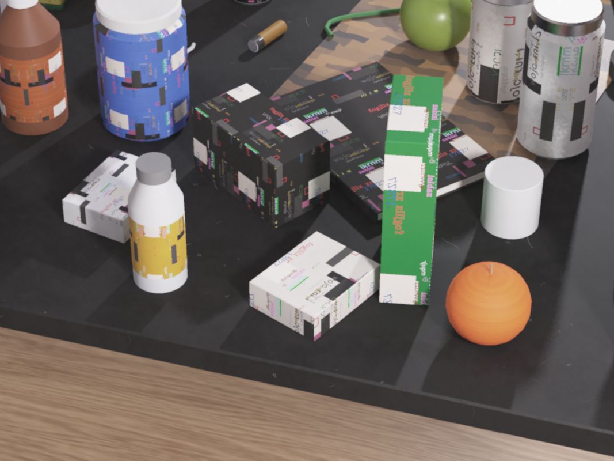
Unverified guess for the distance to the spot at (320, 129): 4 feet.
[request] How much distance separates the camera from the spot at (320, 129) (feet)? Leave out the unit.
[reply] 5.6
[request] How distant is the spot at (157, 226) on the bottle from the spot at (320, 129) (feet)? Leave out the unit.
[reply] 0.9
